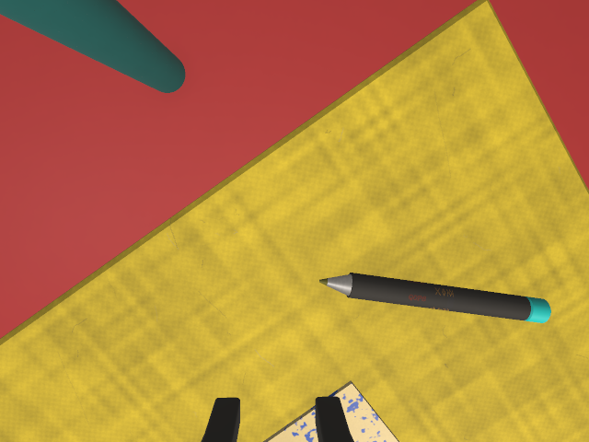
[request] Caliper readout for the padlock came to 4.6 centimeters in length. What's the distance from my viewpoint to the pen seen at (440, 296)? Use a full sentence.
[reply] The pen seen at (440, 296) is at a depth of 14.9 centimeters.
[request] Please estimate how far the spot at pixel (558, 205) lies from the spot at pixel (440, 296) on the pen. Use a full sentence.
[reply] The 3D distance between the spot at pixel (440, 296) on the pen and the spot at pixel (558, 205) comes to 6 centimeters.
